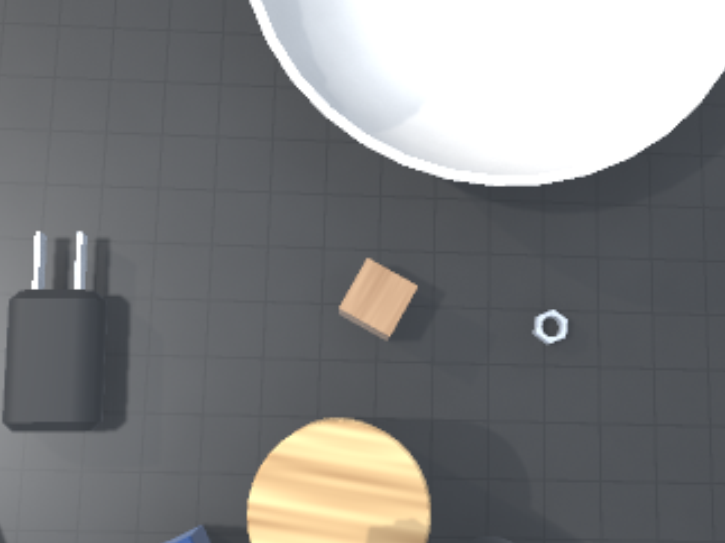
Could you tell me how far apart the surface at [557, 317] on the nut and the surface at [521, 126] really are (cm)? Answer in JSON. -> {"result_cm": 6.3}
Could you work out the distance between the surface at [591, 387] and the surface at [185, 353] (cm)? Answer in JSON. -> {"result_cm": 13.2}
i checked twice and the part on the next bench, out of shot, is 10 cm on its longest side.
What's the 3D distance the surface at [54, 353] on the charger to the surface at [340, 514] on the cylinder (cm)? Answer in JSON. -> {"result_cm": 10.6}
